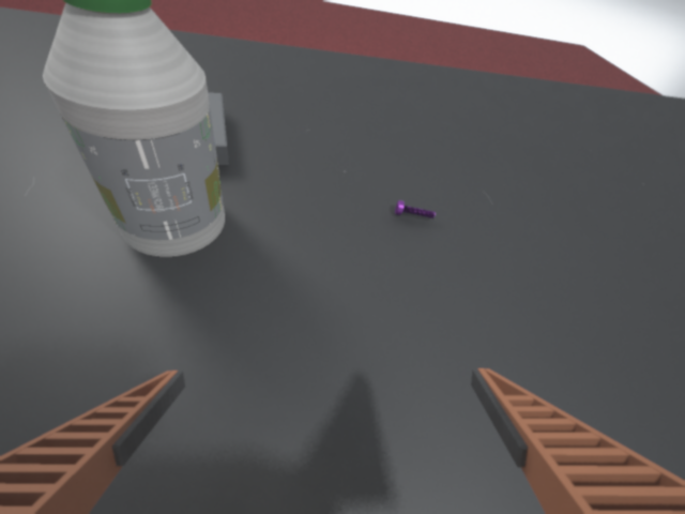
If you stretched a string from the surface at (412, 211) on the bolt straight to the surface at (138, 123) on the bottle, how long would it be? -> Around 18.3 centimetres.
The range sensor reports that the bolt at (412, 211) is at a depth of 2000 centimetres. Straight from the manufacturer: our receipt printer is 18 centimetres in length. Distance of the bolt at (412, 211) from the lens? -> 2000 centimetres can't be right. It looks like about 25.2 centimetres.
